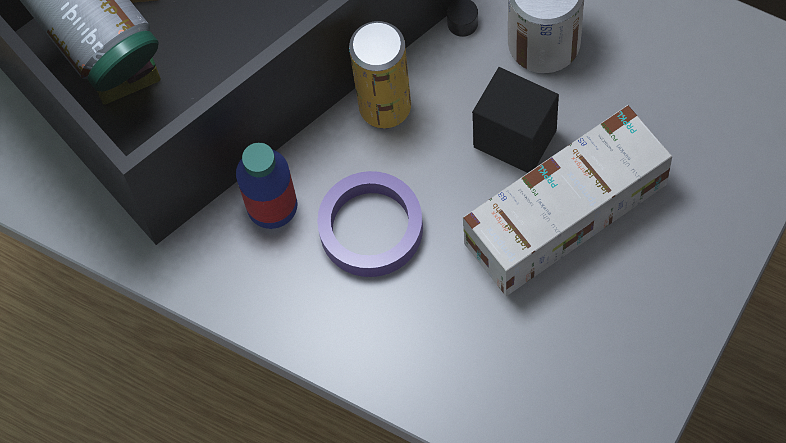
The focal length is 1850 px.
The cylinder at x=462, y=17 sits 1.88 metres from the camera.
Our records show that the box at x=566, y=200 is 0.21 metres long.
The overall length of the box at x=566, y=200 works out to 0.21 metres.
